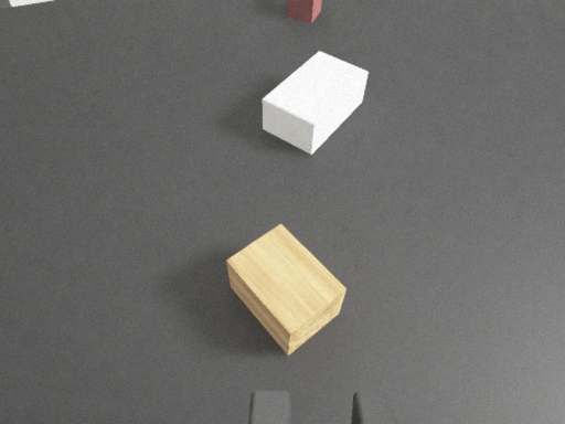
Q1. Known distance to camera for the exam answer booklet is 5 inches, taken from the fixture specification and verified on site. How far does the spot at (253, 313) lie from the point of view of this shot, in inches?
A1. Approximately 8 inches.

